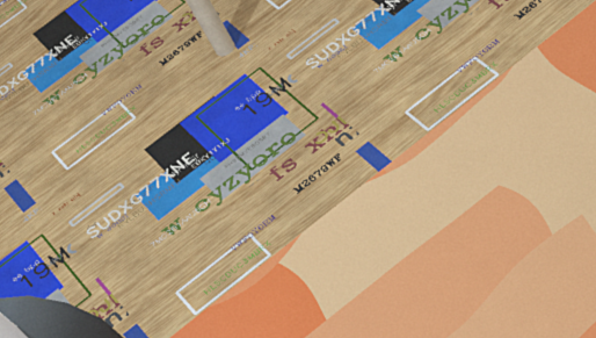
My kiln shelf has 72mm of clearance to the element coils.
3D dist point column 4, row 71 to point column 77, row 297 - 494mm
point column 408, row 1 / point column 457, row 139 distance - 1363mm
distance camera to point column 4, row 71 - 2461mm
